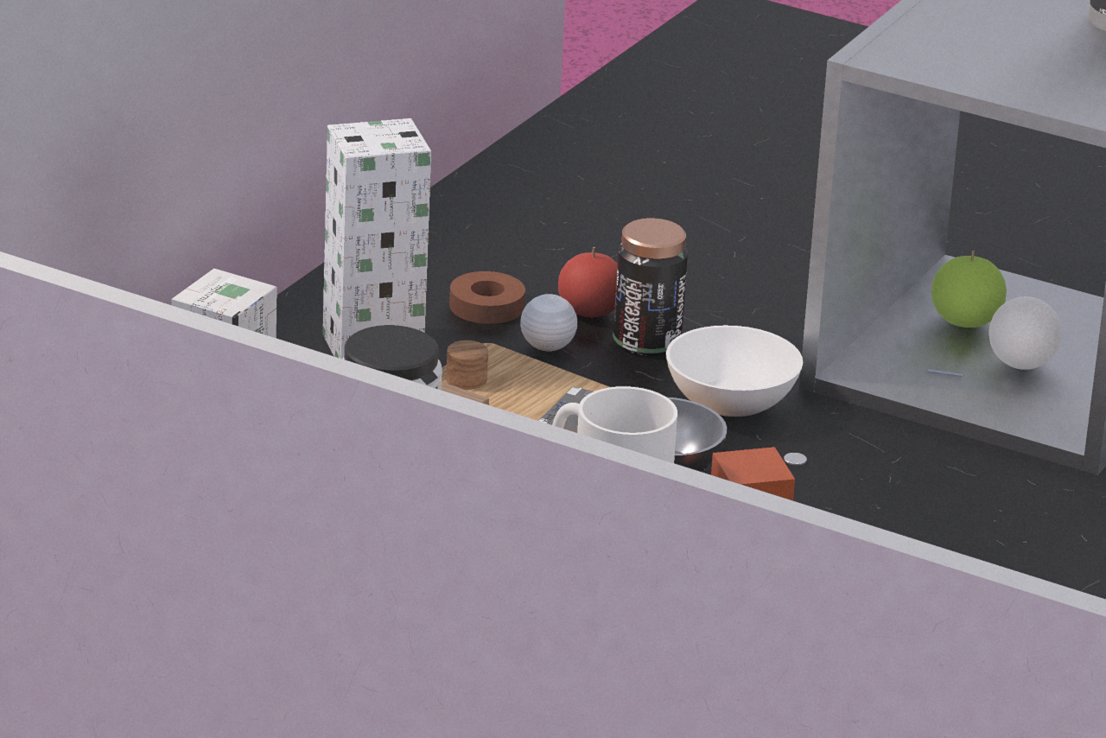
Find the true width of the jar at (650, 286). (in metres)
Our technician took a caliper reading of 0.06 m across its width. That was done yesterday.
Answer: 0.06 m
